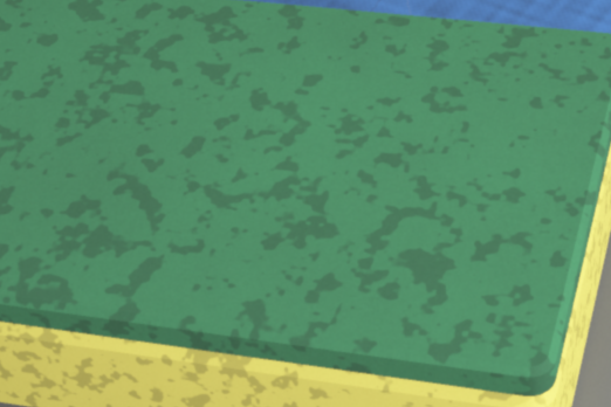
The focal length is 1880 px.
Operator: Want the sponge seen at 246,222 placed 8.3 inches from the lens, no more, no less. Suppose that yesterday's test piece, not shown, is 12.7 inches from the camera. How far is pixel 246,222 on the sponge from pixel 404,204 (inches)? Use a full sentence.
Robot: Going straight from pixel 246,222 on the sponge to pixel 404,204 covers 0.9 inches.
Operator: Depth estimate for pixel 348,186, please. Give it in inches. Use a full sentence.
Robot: The distance between the lens and pixel 348,186 is 11 inches.
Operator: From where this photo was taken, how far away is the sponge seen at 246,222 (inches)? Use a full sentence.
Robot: The sponge seen at 246,222 has a depth from the camera of 10.9 inches.
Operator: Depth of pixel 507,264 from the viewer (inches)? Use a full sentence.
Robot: Seen from the camera, pixel 507,264 lies at a depth of 10.4 inches.
